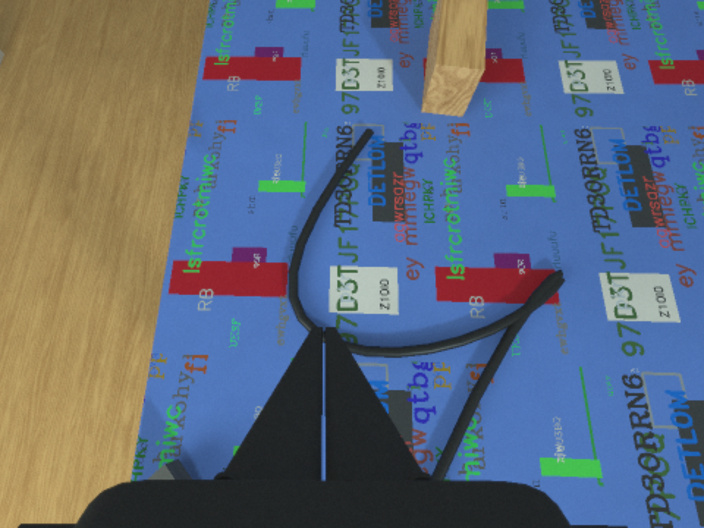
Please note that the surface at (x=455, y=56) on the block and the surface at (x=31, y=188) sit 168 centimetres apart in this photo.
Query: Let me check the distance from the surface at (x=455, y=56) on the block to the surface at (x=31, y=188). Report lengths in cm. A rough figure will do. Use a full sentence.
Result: Between the surface at (x=455, y=56) on the block and the surface at (x=31, y=188), the distance is 168 centimetres.
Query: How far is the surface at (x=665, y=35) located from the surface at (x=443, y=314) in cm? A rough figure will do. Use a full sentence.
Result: Taking depth into account, the surface at (x=665, y=35) and the surface at (x=443, y=314) are 35 centimetres apart.
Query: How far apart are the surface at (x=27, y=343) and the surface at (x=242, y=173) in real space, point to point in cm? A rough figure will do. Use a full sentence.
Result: The direct distance between the surface at (x=27, y=343) and the surface at (x=242, y=173) works out to 136 centimetres.
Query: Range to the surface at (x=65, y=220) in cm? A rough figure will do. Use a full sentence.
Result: In camera coordinates, the surface at (x=65, y=220) has a depth of 137 centimetres.
